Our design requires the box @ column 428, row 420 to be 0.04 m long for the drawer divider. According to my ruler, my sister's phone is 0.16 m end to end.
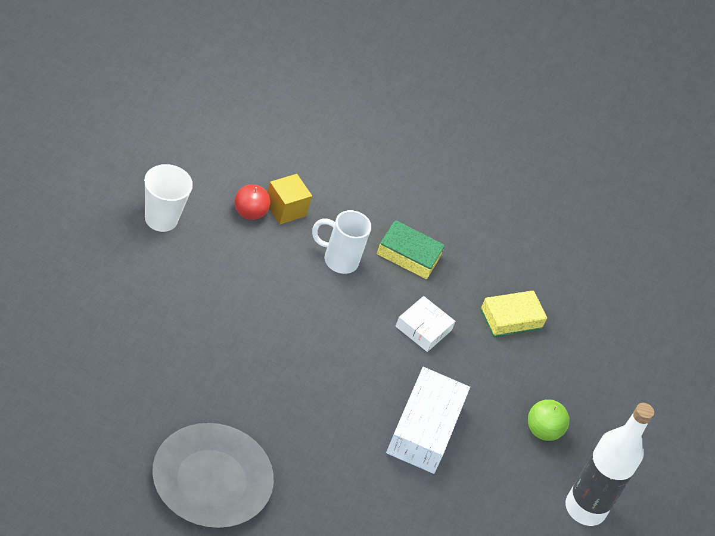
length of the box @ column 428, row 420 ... 0.17 m
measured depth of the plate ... 2.84 m
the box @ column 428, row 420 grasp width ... 0.09 m
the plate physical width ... 0.2 m
